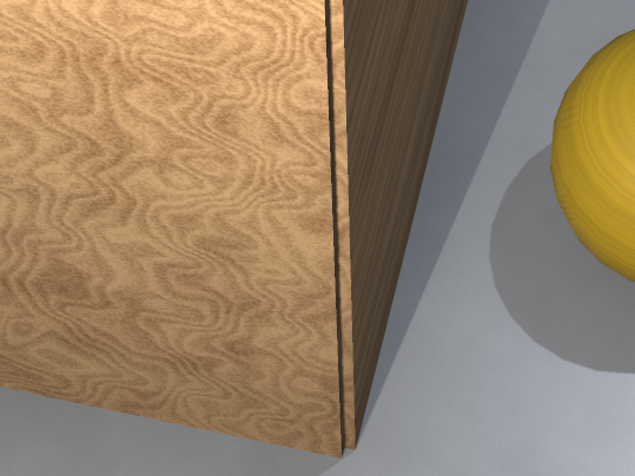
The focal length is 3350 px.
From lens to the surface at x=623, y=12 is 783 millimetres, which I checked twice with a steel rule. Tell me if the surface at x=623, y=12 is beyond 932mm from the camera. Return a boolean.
false
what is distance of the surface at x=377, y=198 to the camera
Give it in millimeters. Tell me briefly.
The camera is 677mm from the surface at x=377, y=198.
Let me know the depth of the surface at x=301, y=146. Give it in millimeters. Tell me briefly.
That's 607mm.
